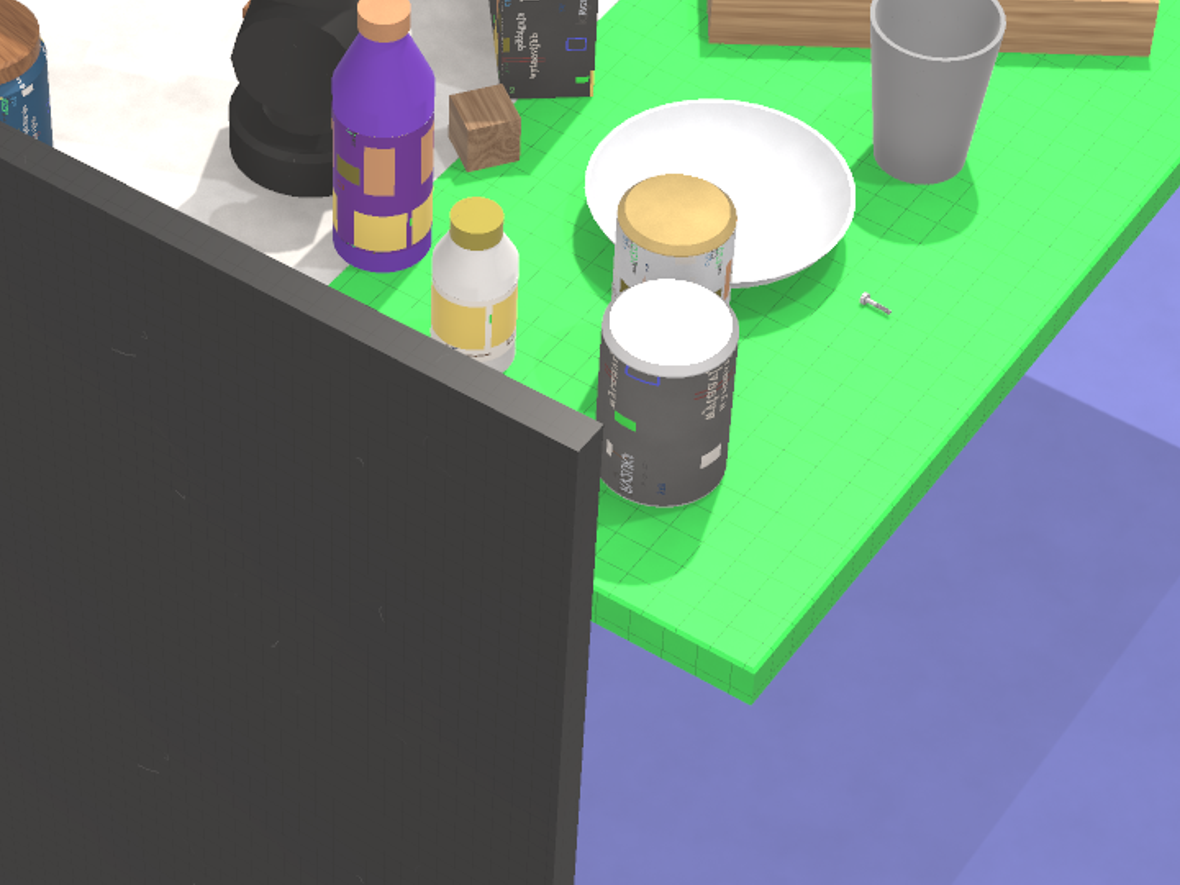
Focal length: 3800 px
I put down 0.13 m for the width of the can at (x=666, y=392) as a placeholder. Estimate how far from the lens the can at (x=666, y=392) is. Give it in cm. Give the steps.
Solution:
True span: about 7.1 cm
Opposite edges: (599, 387), (732, 398)
Span in pixels = sqrt((732 - 599)^2 + (398 - 387)^2) = 133 px
Depth = focal length * true span / span in pixels = 3800 * 7.1 / 133 = 202.9 cm
